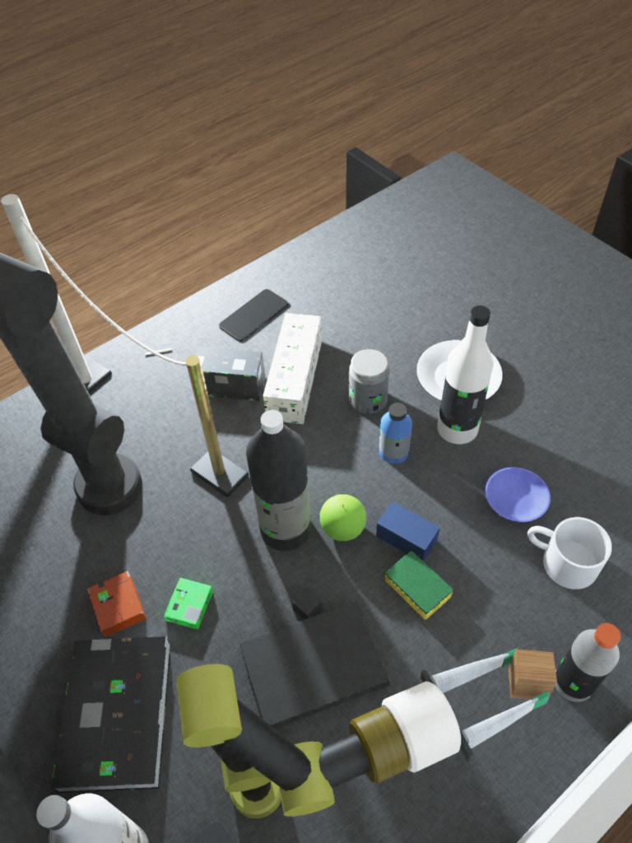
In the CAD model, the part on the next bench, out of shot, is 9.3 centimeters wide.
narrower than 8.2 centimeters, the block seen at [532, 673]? Yes
